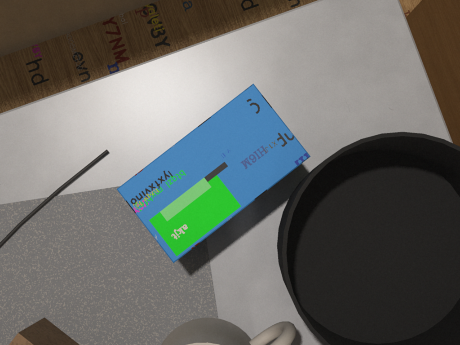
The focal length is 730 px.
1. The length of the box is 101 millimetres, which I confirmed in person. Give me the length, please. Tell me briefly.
The span of the box along its longest direction is 101 millimetres.
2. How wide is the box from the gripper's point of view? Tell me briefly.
In reality, the box is 54 millimetres wide.
